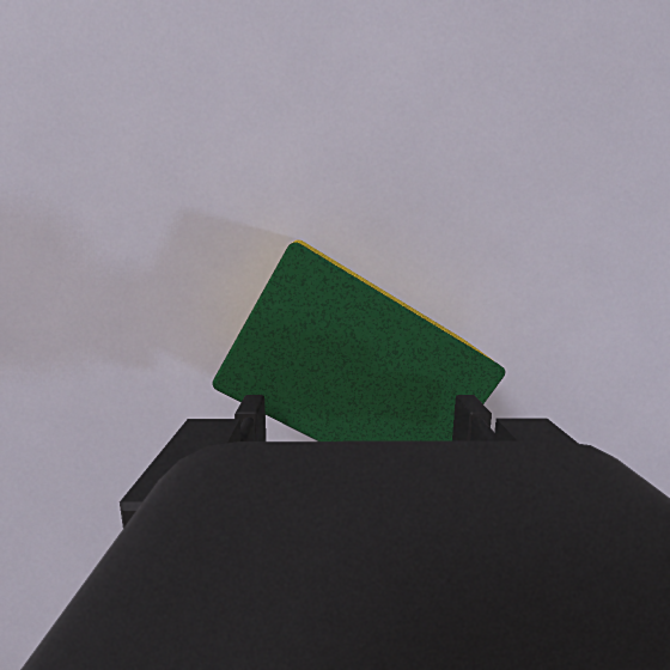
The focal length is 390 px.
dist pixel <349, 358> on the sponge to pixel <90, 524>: 16 cm
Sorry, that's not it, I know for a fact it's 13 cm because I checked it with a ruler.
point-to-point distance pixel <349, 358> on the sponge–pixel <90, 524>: 13 cm
